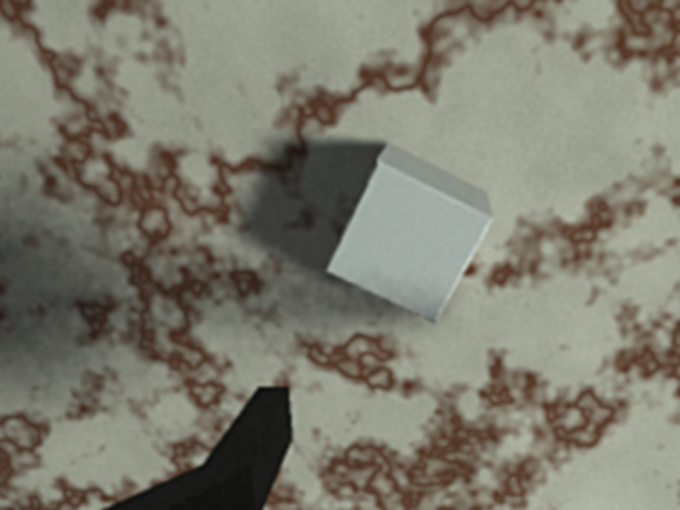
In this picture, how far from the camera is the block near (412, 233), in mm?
Estimated at 157 mm.

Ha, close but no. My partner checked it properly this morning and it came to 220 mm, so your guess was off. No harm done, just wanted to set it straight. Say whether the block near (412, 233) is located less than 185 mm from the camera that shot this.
No

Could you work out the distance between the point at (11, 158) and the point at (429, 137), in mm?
Straight line: 182 mm.

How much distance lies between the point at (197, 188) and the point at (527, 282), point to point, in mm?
Straight line: 151 mm.

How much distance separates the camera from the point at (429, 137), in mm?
The camera is 254 mm from the point at (429, 137).

